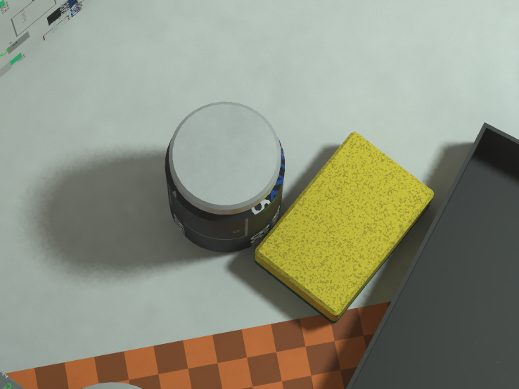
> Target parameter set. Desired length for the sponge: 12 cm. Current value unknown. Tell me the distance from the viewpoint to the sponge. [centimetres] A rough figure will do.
107
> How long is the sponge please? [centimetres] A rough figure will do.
9
